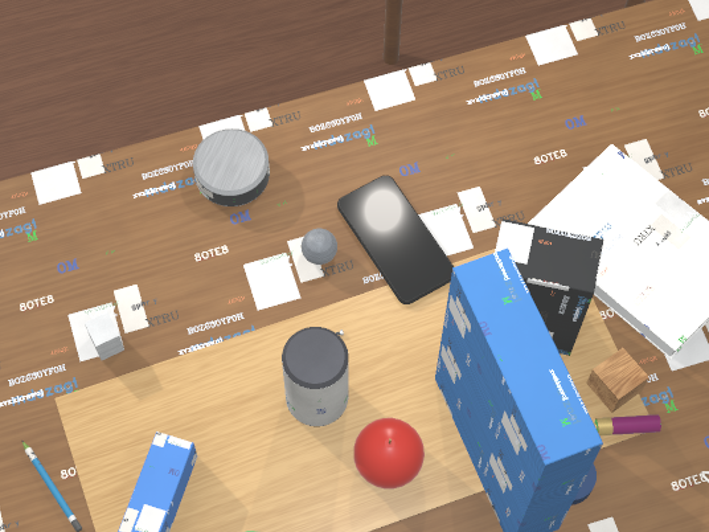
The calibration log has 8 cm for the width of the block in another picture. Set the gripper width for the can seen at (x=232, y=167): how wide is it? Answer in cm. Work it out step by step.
Distance from the camera ≈ 163.7 cm
Edge pixels: (193, 167), (269, 167)
Size in pixels = 269 − 193 = 76 px
Focal length ≈ 1470 px
Real size = distance from the camera × size in pixels ÷ focal length = 163.7 × 76 ÷ 1470 = 8.5 cm
